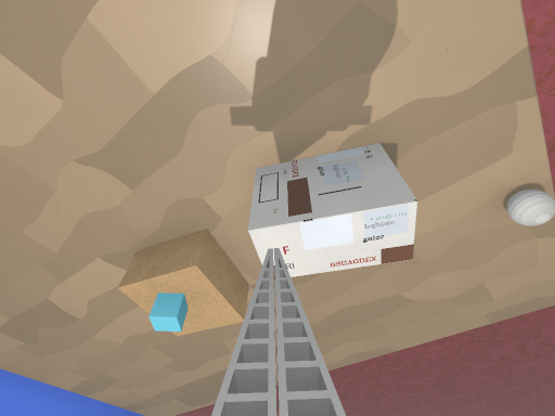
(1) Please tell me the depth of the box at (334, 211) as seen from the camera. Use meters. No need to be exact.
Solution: 0.21
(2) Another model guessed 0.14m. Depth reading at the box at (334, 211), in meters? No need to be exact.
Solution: 0.21
